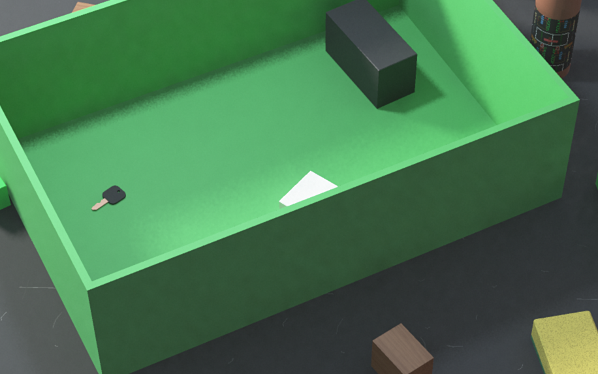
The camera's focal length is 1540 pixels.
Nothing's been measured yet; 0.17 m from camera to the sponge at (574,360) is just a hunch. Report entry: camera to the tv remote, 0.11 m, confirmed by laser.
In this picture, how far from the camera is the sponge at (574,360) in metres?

Around 1.68 m.

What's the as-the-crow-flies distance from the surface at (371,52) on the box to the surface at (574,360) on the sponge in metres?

Around 0.49 m.

